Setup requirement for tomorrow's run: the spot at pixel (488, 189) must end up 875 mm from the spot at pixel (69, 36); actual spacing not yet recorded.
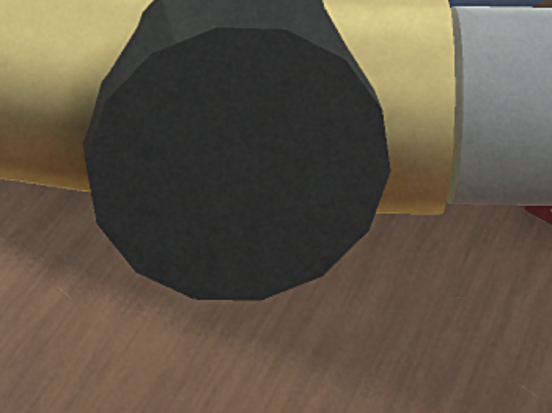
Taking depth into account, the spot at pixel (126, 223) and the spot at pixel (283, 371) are 333 mm apart.
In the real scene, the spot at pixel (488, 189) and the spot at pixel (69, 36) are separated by 140 mm, point to point.
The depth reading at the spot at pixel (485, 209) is 1290 mm.
